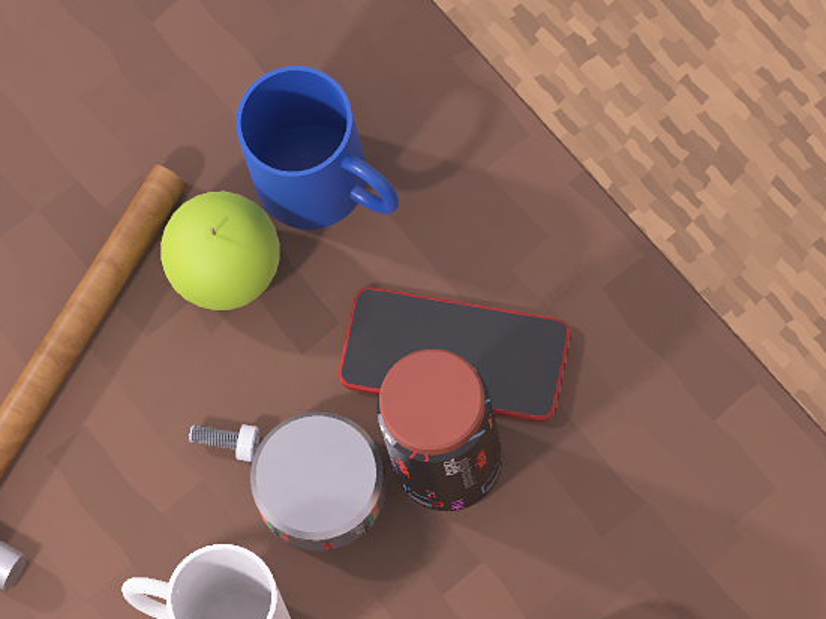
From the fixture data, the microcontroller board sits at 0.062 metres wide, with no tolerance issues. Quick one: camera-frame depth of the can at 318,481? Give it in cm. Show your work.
True span ~ 8.5 cm
Edge pixels: (255, 502), (382, 460)
Span in the image = sqrt((382 - 255)**2 + (502 - 460)**2) = 134 px
Focal length ~ 5100 px
Distance from the camera = focal length * true span / span in the image = 5100 * 8.5 / 134 = 323.5 cm
